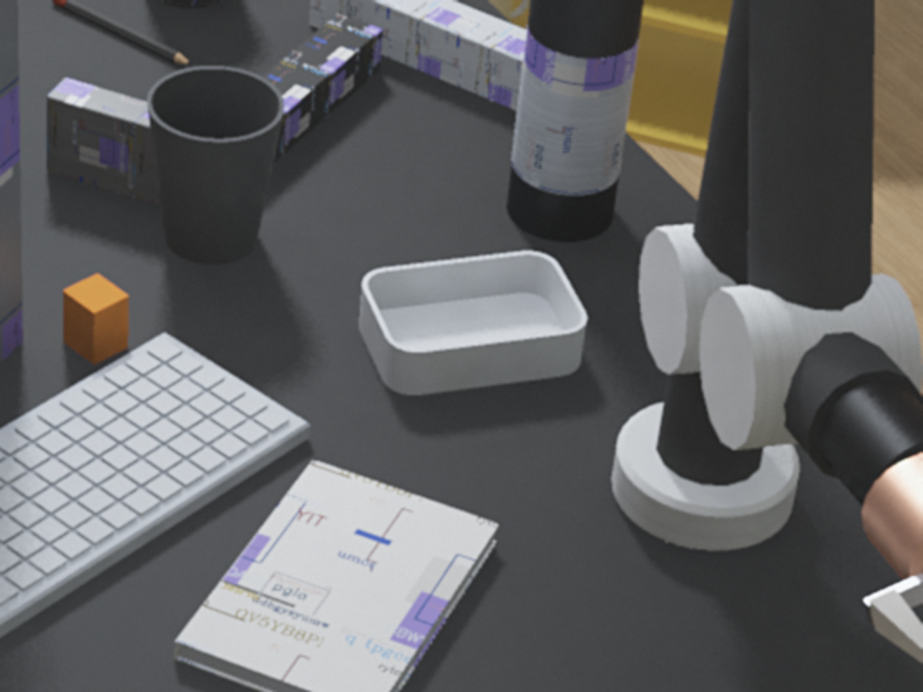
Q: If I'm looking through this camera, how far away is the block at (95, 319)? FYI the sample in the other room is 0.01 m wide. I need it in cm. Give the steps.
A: True size ~ 4.1 cm
Opposite edges: (63, 319), (126, 319)
Size in pixels = 126 - 63 = 63 px
Focal length ~ 2840 px
Depth = focal length * true size / size in pixels = 2840 * 4.1 / 63 = 184.8 cm
